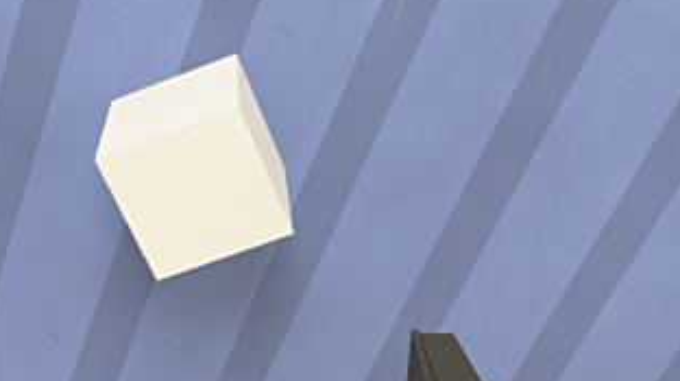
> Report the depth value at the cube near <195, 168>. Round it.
around 16 cm
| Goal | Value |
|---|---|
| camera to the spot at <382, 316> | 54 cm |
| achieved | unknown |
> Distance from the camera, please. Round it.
around 21 cm
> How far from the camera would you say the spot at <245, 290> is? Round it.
around 20 cm
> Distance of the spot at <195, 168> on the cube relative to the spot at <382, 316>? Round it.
around 7 cm
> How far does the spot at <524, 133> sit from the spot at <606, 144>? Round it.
around 2 cm
